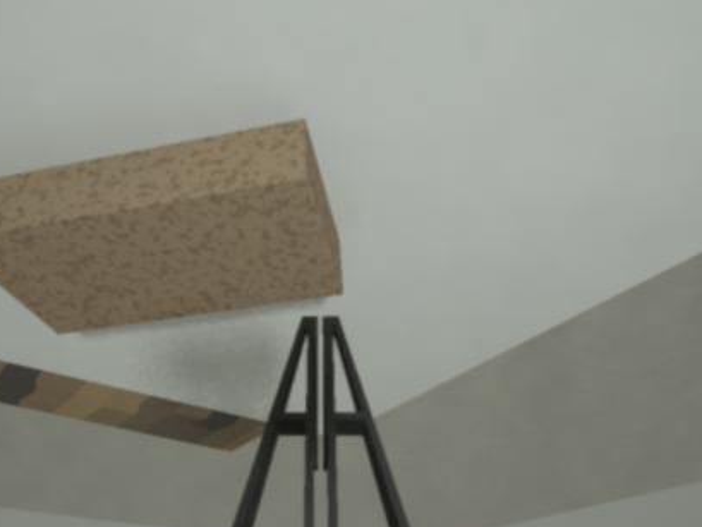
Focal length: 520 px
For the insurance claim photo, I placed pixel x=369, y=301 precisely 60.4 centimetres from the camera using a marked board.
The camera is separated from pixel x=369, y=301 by 60.4 centimetres.
